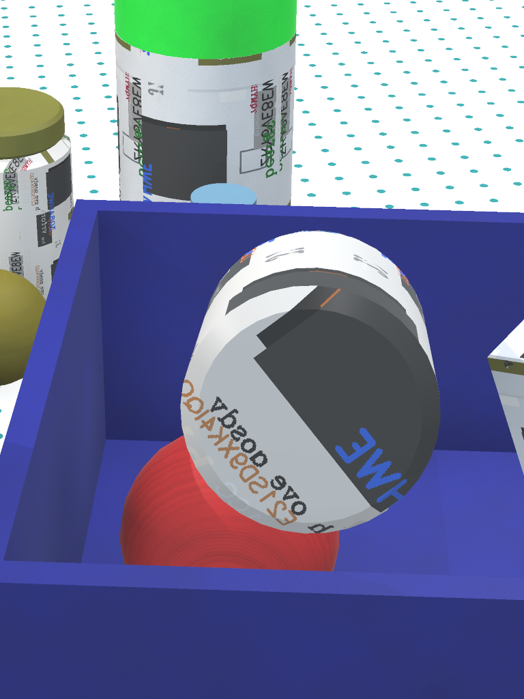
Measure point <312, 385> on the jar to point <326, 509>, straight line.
roughly 1.6 inches
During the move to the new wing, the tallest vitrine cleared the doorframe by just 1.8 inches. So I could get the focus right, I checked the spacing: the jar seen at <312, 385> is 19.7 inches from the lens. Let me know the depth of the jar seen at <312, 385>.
19.7 inches
